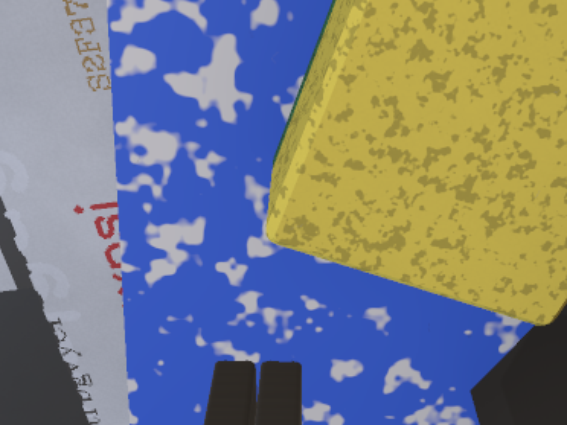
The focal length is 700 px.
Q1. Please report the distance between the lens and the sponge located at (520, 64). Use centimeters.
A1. 12.4 cm

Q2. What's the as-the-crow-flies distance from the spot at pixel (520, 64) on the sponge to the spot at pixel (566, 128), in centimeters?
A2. 1.6 cm

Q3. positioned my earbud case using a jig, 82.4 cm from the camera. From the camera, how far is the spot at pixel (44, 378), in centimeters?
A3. 21.4 cm

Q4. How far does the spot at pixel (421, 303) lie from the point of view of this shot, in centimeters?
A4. 19.5 cm

